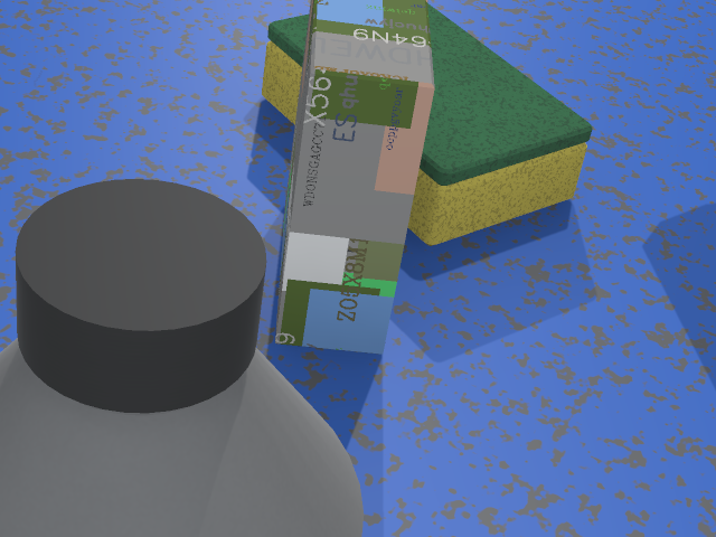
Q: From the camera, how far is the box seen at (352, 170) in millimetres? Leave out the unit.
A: 342
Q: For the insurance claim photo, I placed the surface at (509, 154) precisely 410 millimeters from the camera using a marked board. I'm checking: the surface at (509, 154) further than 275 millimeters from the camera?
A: Yep.
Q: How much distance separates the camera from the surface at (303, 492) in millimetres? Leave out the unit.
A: 182
